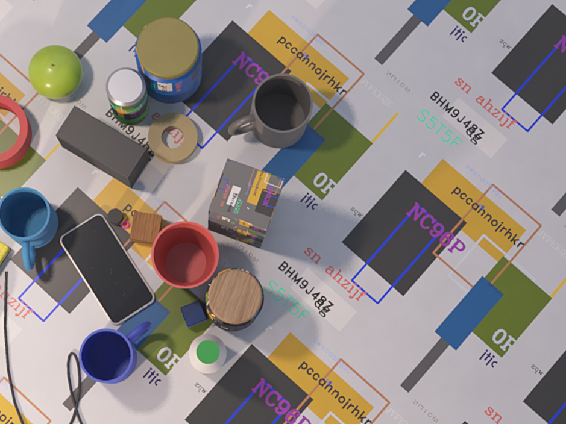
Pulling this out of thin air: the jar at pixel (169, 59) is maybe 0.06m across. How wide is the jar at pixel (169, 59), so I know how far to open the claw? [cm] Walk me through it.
Distance ≈ 174.0 cm
Endpoints: (135, 60), (201, 60)
Apparent size = 201 − 135 = 66 px
Focal length ≈ 1310 px
Physical size = distance × apparent size ÷ focal length = 174.0 × 66 ÷ 1310 = 8.8 cm
